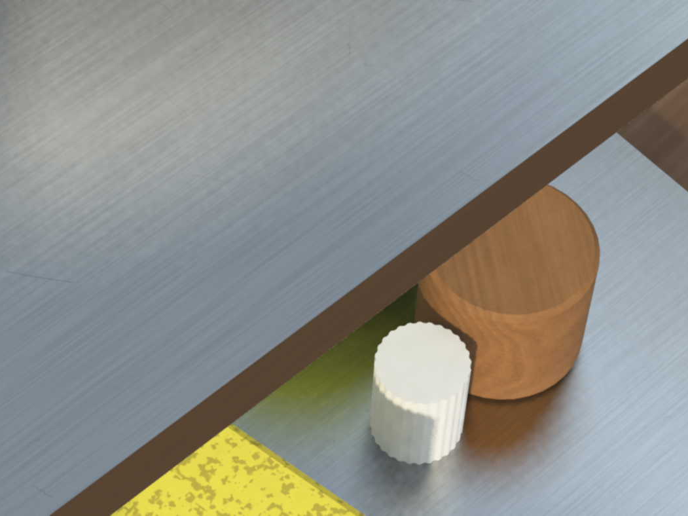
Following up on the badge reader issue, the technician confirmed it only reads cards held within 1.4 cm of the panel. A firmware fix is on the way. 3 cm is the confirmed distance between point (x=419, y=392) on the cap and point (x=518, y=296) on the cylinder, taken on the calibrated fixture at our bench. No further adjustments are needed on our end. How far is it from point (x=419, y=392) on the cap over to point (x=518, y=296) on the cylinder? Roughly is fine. 3 cm
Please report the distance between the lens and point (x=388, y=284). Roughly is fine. 25 cm
